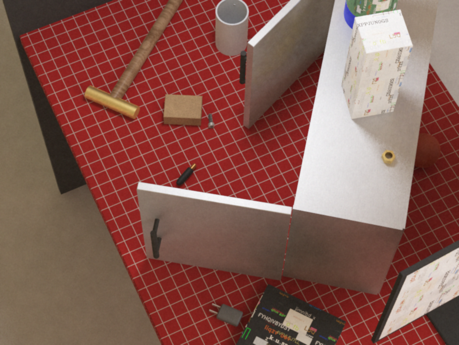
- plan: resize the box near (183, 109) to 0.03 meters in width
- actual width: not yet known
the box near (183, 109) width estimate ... 0.07 meters.
